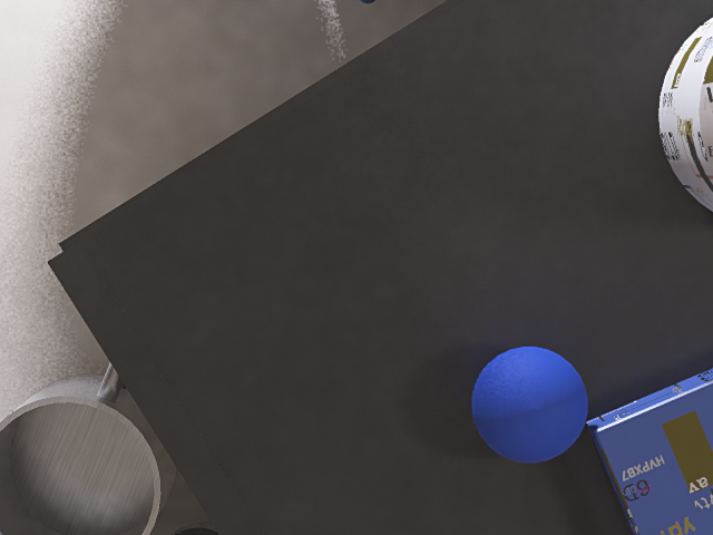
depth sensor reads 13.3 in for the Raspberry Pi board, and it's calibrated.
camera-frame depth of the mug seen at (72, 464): 45.9 in.
